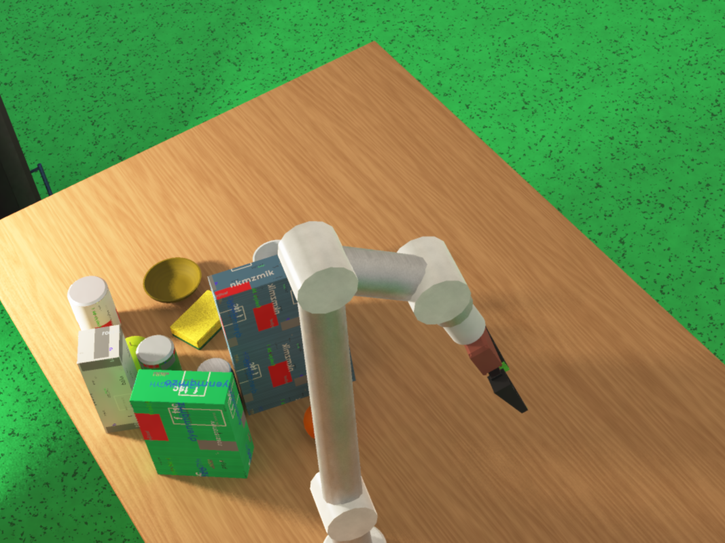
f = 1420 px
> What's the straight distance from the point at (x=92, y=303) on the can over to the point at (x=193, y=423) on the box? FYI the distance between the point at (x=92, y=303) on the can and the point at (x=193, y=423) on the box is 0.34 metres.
0.34 metres
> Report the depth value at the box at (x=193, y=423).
2 metres
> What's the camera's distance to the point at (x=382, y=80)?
2.67 metres
